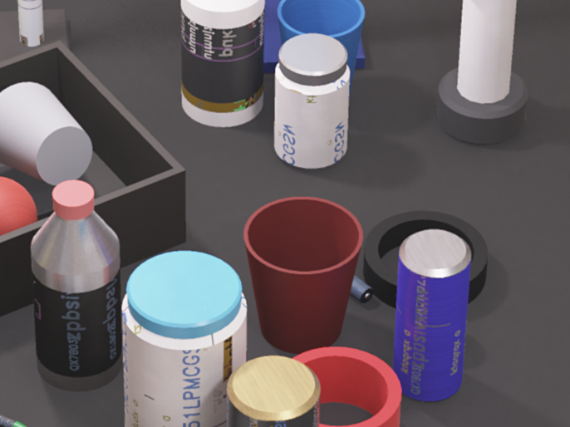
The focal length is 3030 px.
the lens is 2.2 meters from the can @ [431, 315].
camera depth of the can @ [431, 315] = 2.2 meters
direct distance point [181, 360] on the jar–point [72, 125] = 0.33 meters
